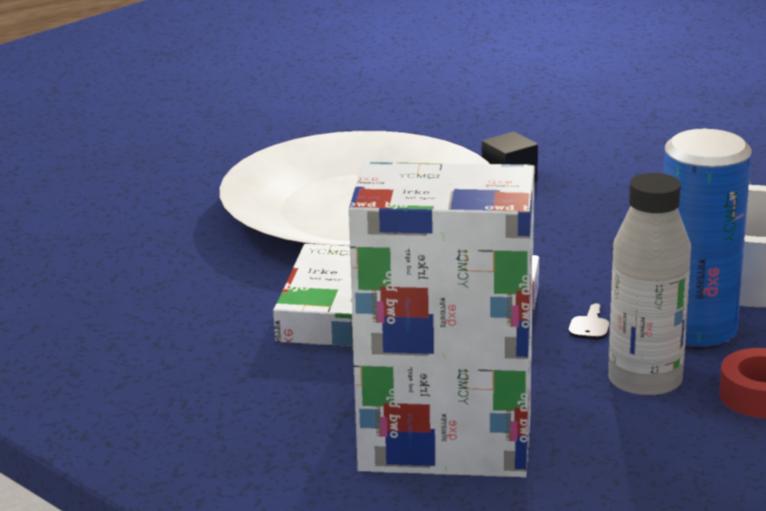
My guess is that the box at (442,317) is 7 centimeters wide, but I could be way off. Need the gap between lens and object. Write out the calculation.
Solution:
Real span ≈ 9.8 cm
Opposite edges: (352, 317), (531, 320)
Apparent span = √((531 - 352)² + (320 - 317)²) = 179 px
Focal length ≈ 1740 px
Depth = focal length · real span / apparent span = 1740 · 9.8 / 179 = 95.3 cm
